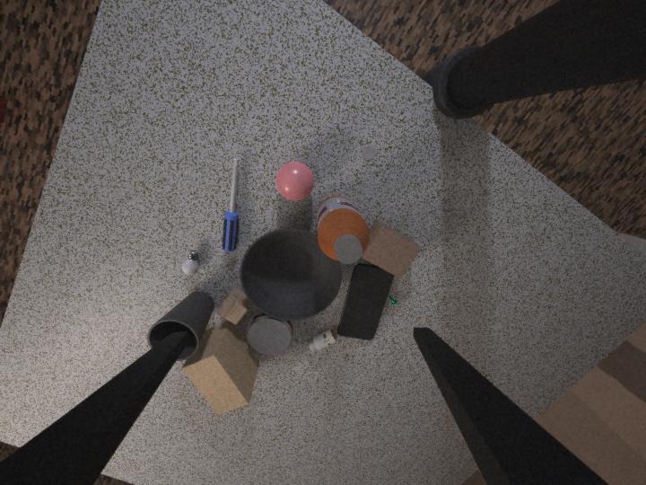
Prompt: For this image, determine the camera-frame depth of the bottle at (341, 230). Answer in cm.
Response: approx. 31.3 centimeters

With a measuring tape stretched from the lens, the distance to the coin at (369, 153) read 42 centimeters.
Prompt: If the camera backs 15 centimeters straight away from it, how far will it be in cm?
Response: 57 centimeters

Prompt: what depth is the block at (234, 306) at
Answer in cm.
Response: approx. 45.8 centimeters

